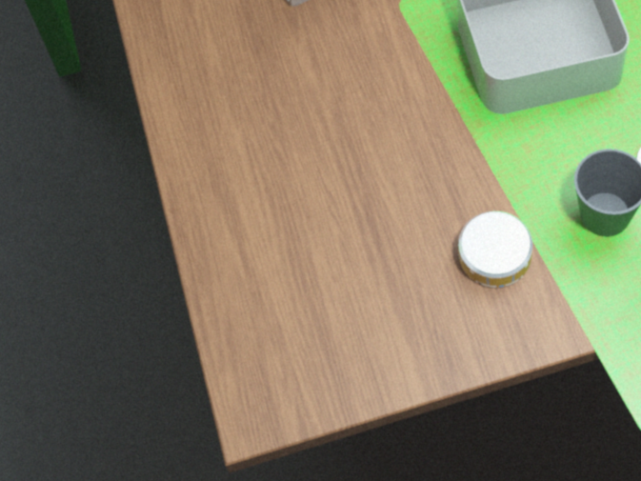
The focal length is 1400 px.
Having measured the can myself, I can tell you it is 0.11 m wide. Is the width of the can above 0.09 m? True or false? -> True
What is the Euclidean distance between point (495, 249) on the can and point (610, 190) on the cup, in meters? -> ~0.22 m
